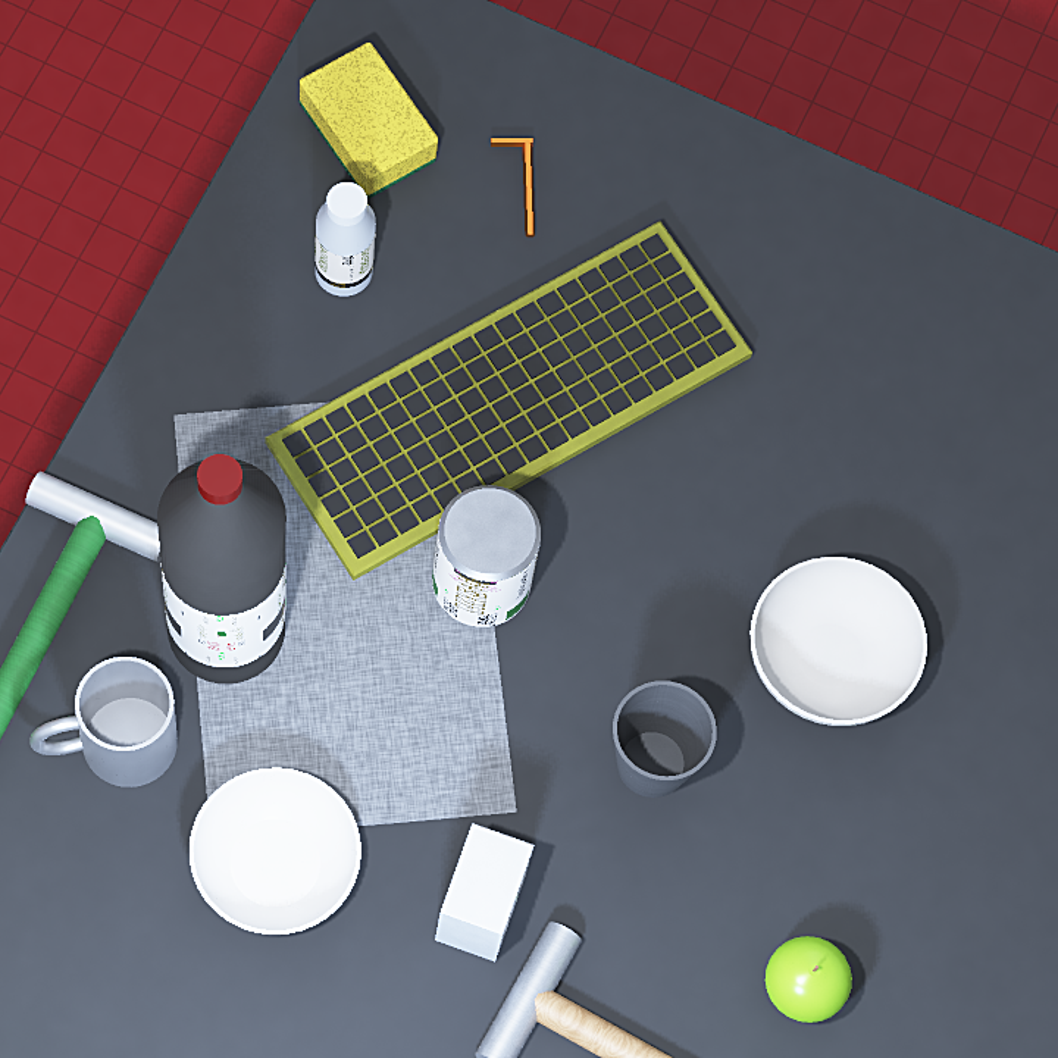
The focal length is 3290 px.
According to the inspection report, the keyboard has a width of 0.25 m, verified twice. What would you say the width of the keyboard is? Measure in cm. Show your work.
True size = 25.0 cm (from the question)
There's nothing to calculate: the width is 25.0 cm.
